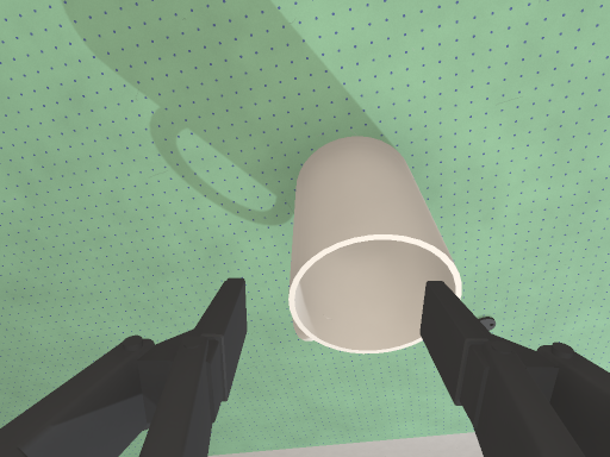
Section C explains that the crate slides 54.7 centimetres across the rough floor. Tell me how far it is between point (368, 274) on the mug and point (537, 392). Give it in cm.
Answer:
Approximately 18.2 centimetres.
